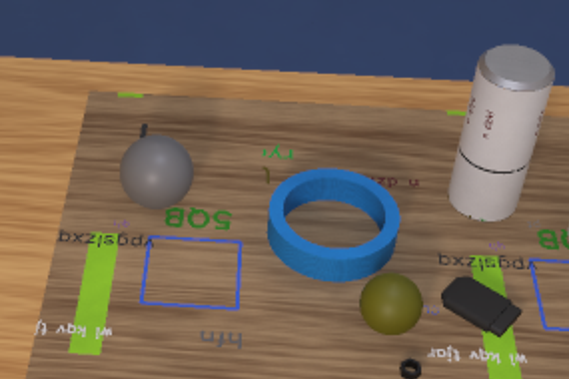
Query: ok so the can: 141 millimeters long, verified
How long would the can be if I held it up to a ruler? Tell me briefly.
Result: It's 141 millimeters.
